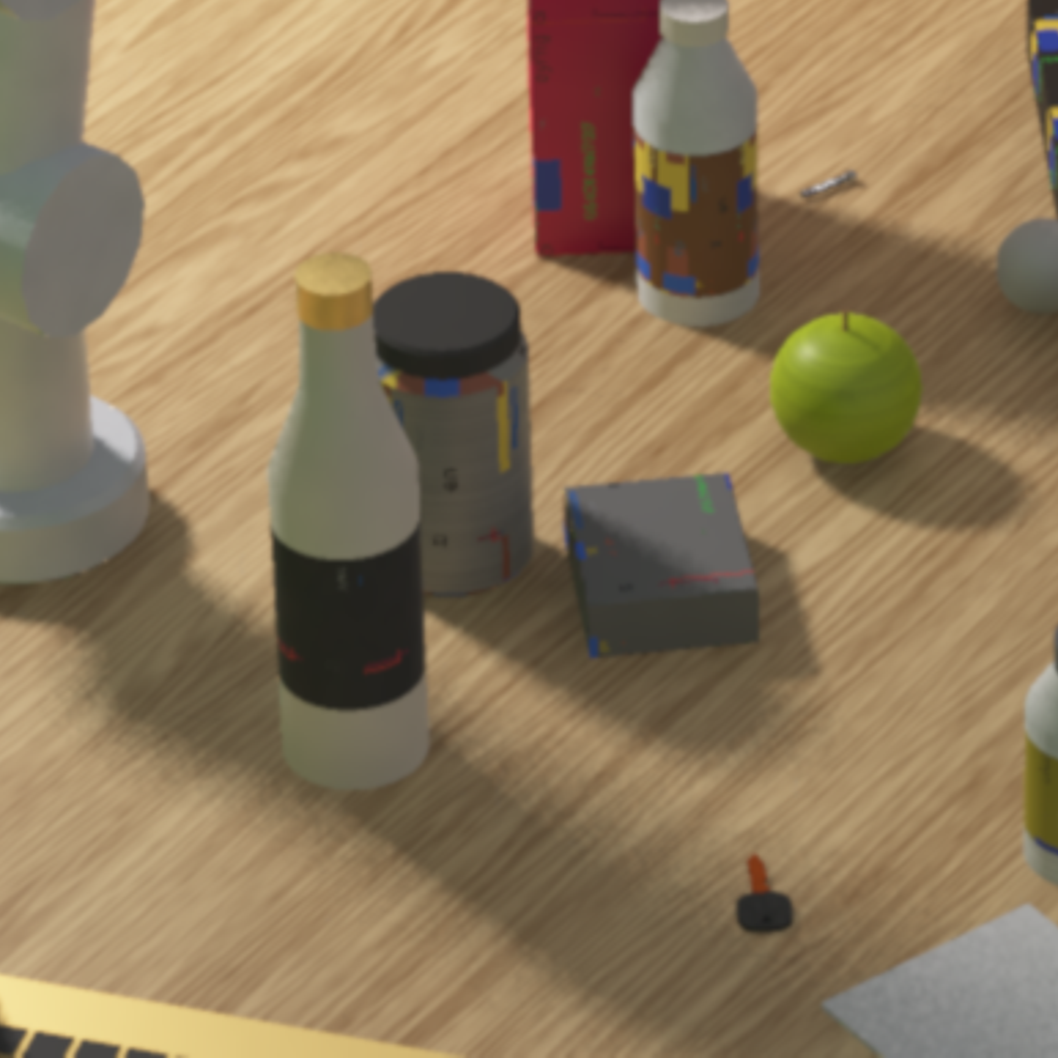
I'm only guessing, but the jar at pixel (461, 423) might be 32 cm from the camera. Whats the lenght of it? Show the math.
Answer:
Depth ~ 294.2 cm
Edges: (442, 271), (482, 589)
Span in pixels = sqrt((482 - 442)**2 + (589 - 271)**2) = 321 px
Focal length ~ 7030 px
Actual span = depth * span in pixels / focal length = 294.2 * 321 / 7030 = 13.4 cm
